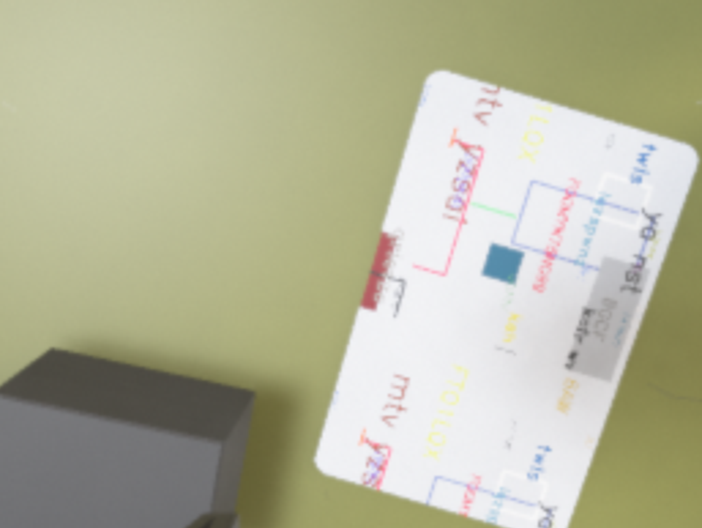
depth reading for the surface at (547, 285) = 18 cm
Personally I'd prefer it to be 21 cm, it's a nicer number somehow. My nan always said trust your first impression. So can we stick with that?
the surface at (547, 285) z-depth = 18 cm
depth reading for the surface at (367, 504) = 20 cm
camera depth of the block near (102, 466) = 18 cm
